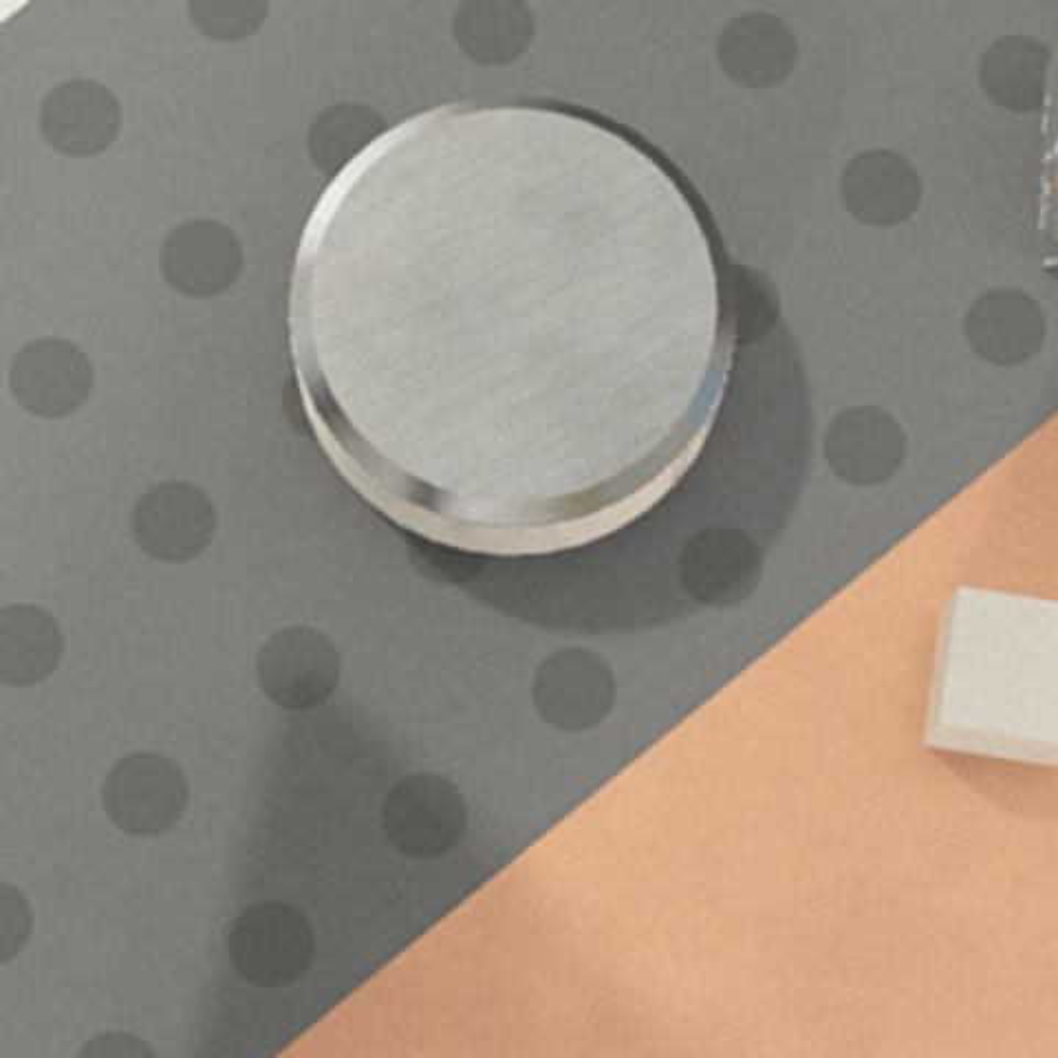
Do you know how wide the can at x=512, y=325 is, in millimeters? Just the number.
84

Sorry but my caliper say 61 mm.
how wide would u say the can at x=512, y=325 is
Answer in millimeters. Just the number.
61

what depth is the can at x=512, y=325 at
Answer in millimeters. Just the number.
484

